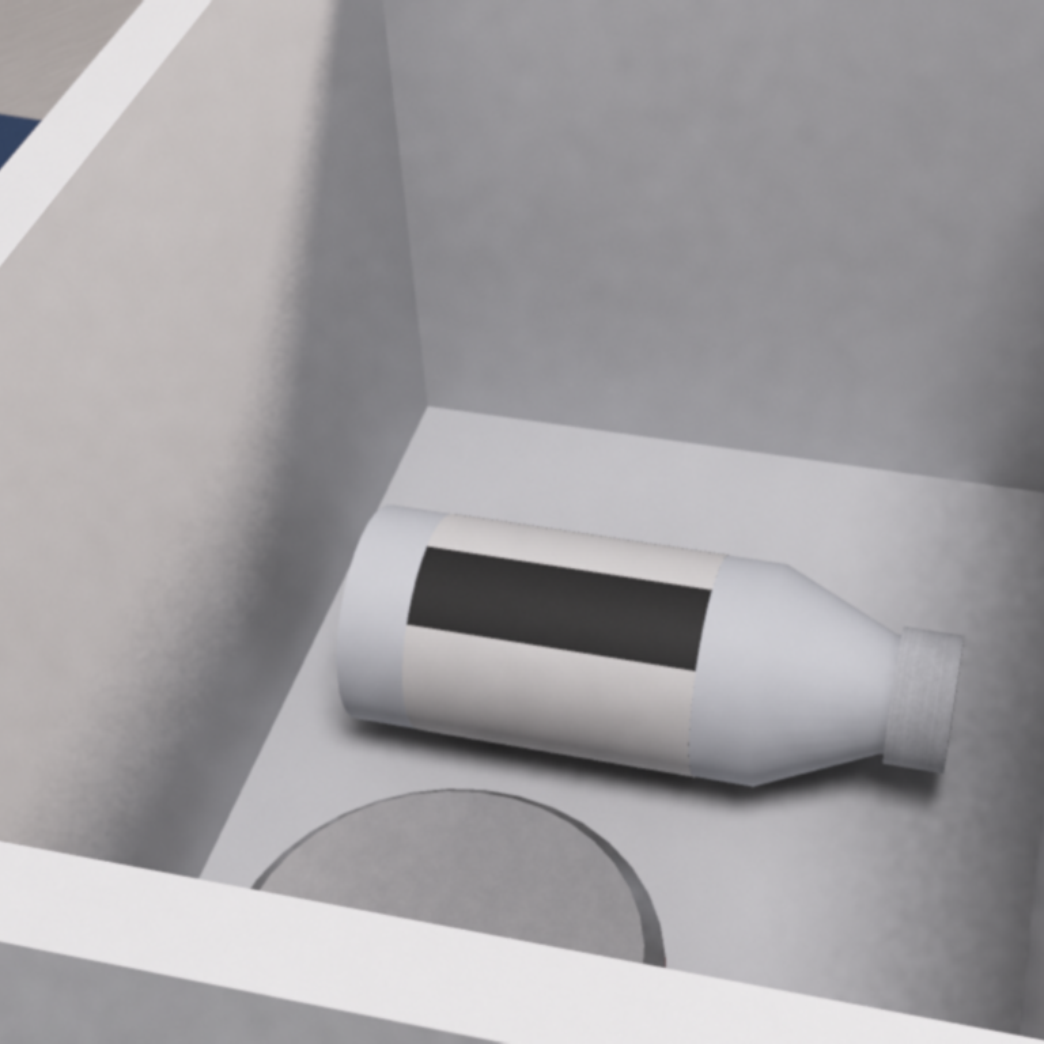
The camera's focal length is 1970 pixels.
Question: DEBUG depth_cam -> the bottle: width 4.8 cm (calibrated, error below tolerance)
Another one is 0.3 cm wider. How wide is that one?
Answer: 5.1 cm

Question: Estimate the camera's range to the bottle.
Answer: About 41.4 cm

